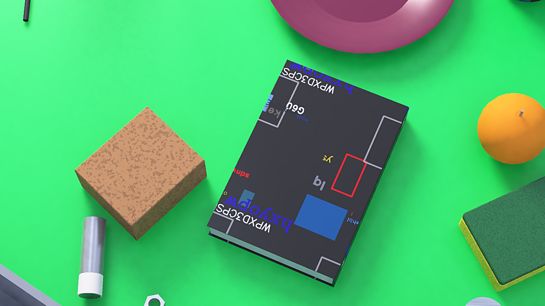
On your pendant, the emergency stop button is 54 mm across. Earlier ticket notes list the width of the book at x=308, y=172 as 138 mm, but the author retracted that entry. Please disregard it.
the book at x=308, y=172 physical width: 123 mm
